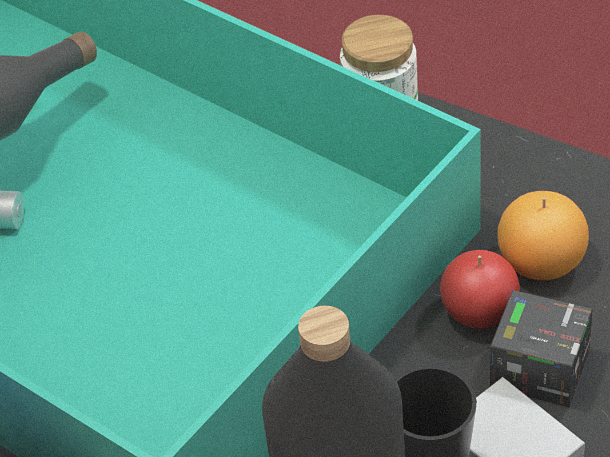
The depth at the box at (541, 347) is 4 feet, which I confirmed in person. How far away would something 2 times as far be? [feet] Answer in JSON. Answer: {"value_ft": 8}
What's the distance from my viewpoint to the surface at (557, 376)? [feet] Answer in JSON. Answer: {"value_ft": 4}
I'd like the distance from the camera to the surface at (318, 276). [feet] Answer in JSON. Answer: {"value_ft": 4}
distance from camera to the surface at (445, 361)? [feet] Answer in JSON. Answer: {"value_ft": 4}
